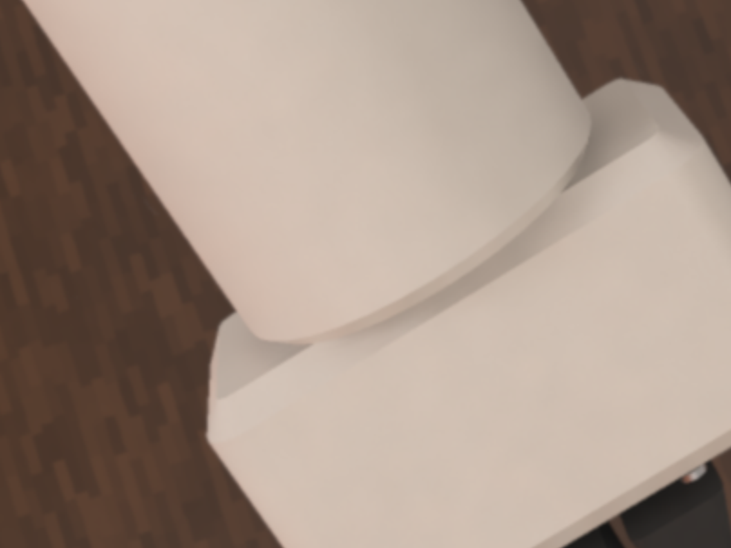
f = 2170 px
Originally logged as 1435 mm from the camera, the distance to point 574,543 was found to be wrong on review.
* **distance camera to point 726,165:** 1498 mm.
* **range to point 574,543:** 370 mm.
